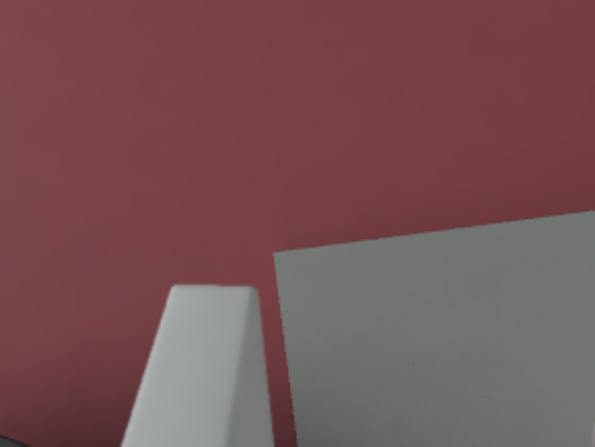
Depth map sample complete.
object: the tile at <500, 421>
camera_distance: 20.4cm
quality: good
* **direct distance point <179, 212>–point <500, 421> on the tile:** 6.7cm
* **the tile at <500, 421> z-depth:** 20.4cm
